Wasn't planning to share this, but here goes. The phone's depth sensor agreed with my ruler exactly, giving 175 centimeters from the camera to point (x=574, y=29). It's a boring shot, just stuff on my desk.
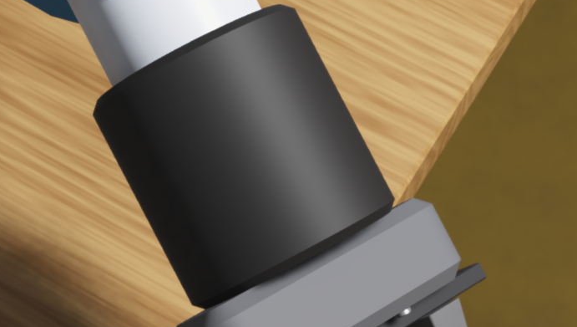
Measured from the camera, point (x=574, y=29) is 175 centimeters away.
